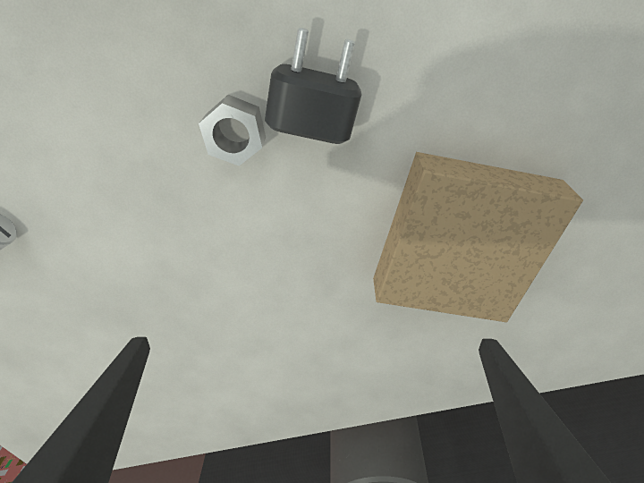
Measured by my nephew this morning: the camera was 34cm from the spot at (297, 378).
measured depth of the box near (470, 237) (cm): 23
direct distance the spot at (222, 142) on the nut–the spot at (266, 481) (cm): 61
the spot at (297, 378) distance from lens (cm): 34
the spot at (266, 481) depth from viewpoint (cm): 66
